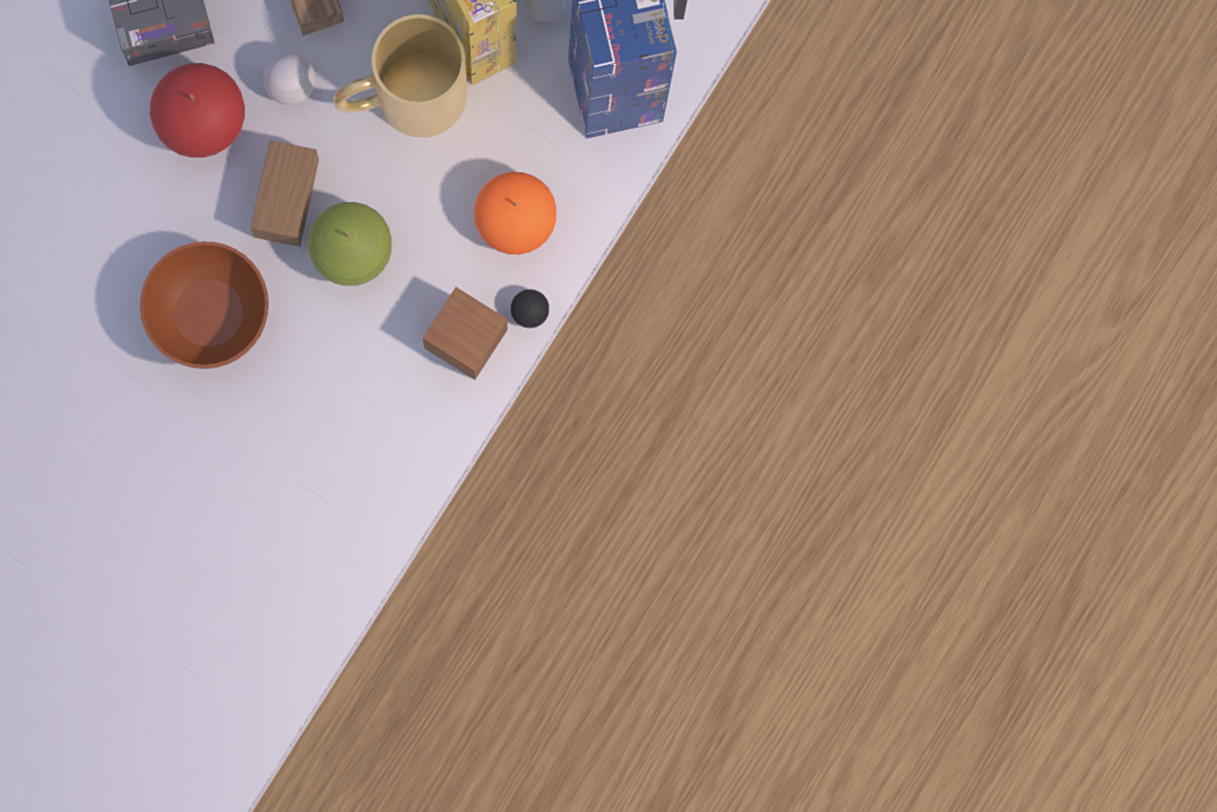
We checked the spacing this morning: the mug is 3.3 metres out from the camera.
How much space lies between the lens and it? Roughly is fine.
3.3 metres
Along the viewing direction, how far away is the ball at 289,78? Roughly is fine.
About 3.3 metres
